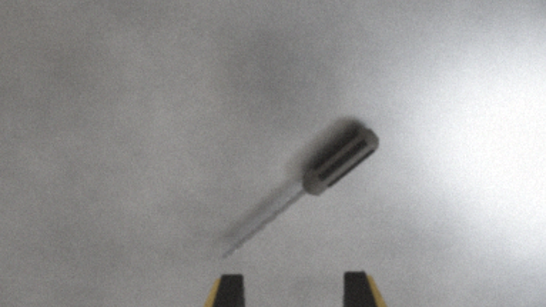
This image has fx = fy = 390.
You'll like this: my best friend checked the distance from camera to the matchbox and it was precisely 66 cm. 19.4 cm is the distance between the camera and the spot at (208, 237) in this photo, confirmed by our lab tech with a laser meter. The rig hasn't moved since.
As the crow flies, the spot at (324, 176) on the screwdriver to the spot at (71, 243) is 12.8 cm.
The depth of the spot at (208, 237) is 19.4 cm.
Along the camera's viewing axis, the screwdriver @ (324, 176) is 16.7 cm out.
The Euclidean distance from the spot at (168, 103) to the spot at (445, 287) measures 17 cm.
